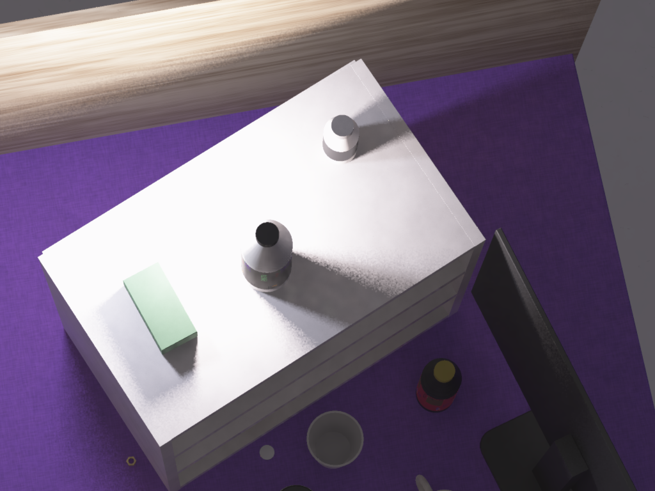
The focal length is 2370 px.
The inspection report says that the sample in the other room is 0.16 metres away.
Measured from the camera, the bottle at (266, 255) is 2.99 metres away.
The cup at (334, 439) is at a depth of 3.54 metres.
